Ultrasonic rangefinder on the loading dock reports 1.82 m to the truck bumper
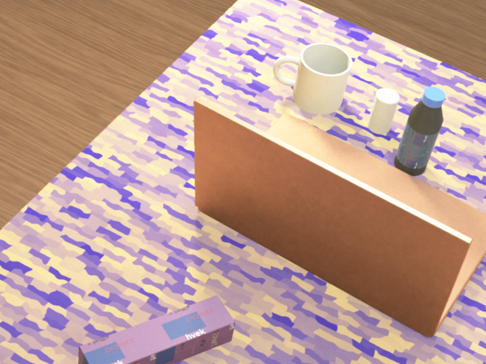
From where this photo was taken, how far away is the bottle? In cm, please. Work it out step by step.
Physical size ~ 4.6 cm
Edges: (406, 125), (437, 136)
Apparent size = sqrt((437 - 406)**2 + (136 - 125)**2) = 33 px
Focal length ~ 1040 px
Depth = focal length * physical size / apparent size = 1040 * 4.6 / 33 = 145.0 cm
